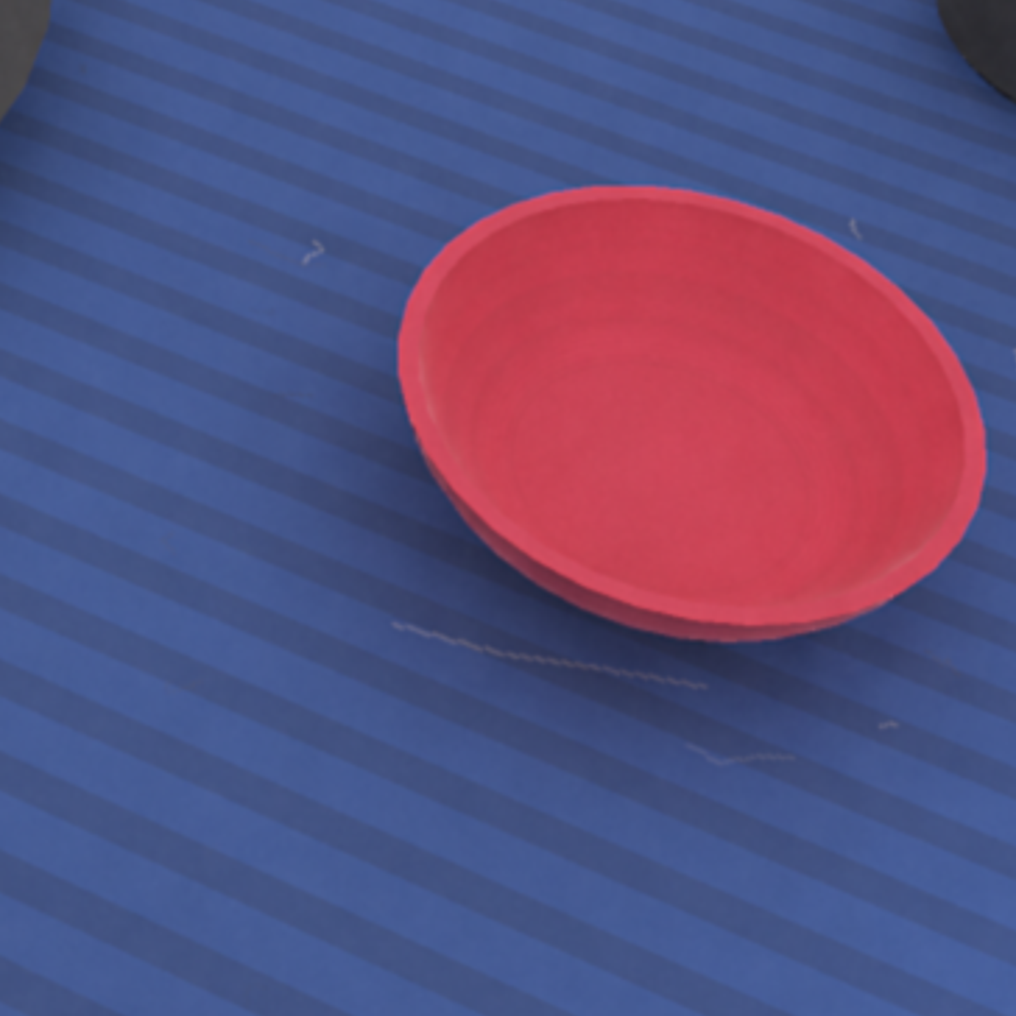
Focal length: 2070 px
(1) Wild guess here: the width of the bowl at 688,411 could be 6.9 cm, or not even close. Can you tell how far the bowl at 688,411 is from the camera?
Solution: Somewhere near 33.9 cm.
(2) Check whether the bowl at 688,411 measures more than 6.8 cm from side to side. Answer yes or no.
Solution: Yes
